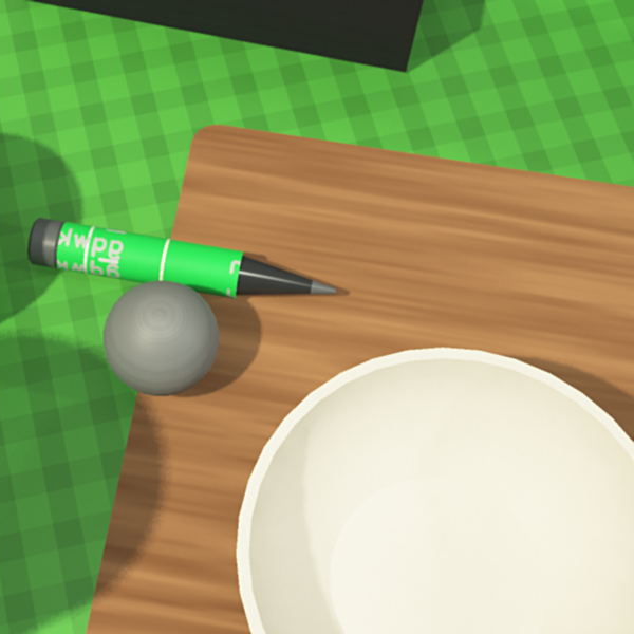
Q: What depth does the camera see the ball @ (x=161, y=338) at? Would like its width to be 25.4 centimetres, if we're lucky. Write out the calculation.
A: Physical size ≈ 3.2 cm
Edges: (104, 338), (218, 338)
Apparent size = 218 - 104 = 114 px
Focal length ≈ 1230 px
Depth = focal length · physical size / apparent size = 1230 · 3.2 / 114 = 34.5 cm
